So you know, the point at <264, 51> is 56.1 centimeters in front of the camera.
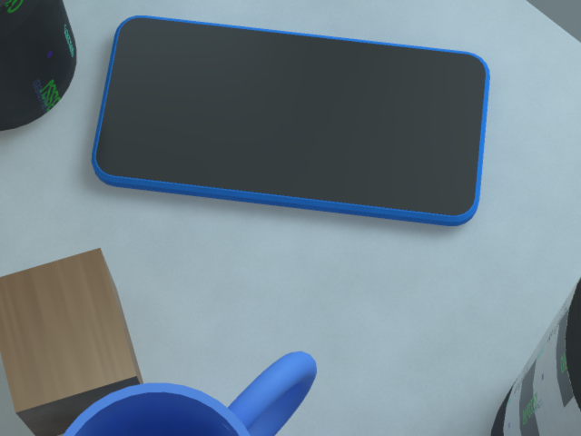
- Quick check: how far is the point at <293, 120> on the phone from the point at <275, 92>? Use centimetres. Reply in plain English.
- I get 1.4 centimeters.
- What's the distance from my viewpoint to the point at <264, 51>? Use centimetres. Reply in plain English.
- It's 56.1 centimeters, as stated.
